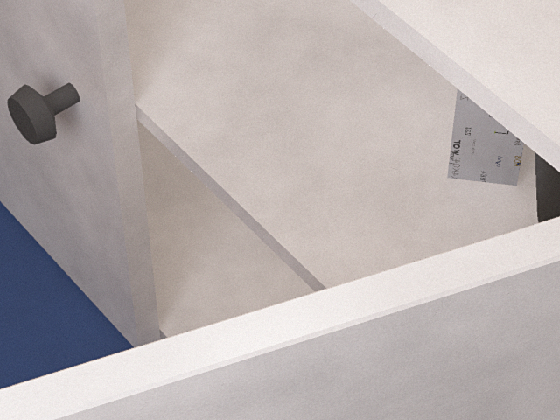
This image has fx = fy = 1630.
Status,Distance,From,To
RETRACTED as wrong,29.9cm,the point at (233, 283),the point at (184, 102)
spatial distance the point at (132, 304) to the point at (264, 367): 39.7cm.
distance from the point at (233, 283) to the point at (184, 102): 17.8cm.
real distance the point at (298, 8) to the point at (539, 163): 16.9cm.
